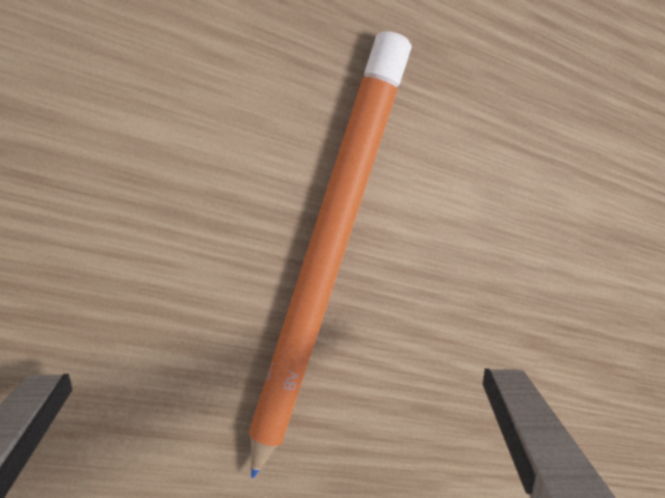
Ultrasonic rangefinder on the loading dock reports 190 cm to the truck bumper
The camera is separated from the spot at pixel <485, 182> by 15.3 cm.
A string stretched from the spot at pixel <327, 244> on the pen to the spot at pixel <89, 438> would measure 7 cm.
